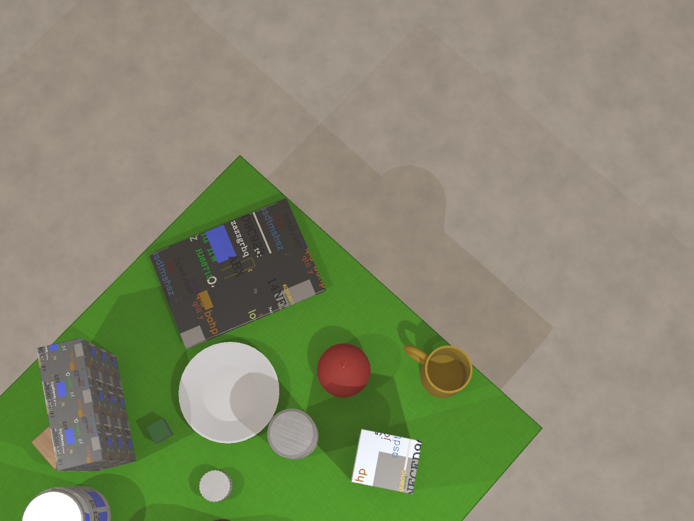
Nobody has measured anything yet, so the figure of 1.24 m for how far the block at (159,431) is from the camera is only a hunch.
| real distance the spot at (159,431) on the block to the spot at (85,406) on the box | 0.18 m |
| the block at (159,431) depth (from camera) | 1.38 m |
